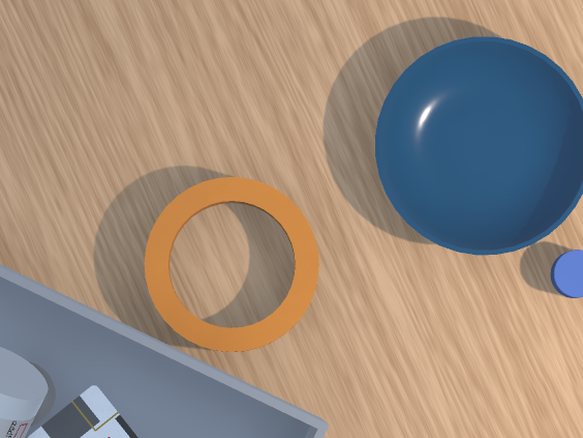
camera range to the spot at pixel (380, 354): 1.91 meters
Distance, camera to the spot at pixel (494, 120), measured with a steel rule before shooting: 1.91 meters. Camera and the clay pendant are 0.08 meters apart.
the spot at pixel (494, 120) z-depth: 1.91 meters
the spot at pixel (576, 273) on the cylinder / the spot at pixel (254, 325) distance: 0.19 meters
